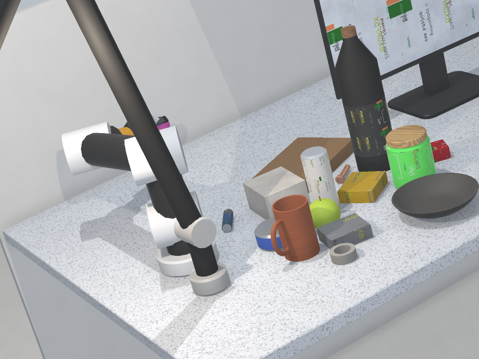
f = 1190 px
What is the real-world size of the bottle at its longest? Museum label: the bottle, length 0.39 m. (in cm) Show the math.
Physical span = 39.0 cm (your figure)
There's nothing to calculate: the length is 39.0 cm.
